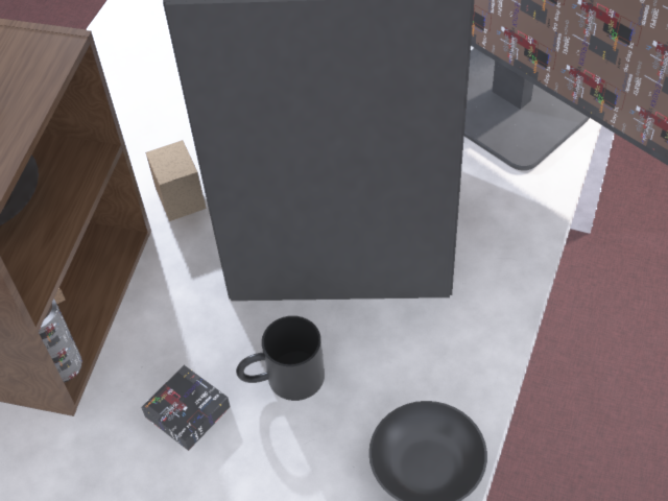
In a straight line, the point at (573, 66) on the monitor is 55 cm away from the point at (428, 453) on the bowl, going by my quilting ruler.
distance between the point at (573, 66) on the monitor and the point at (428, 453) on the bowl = 55 cm
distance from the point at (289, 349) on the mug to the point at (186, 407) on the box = 15.1 cm
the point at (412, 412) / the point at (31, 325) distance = 45.2 cm
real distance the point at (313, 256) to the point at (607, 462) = 86.4 cm
